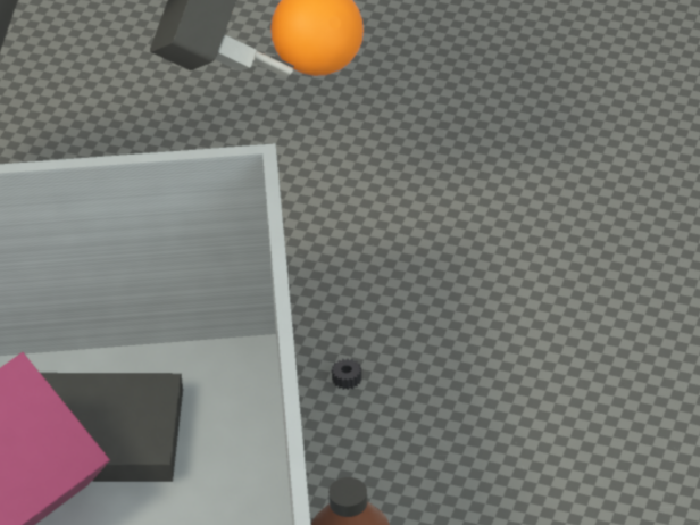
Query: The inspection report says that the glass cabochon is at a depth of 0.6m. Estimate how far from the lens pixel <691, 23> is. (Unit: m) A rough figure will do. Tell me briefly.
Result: That's 2.7m.
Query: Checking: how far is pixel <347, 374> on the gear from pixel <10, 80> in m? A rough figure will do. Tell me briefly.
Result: It comes to 0.5m.
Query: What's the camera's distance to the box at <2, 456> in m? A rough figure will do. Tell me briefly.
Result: The box at <2, 456> sits about 2.2m away.
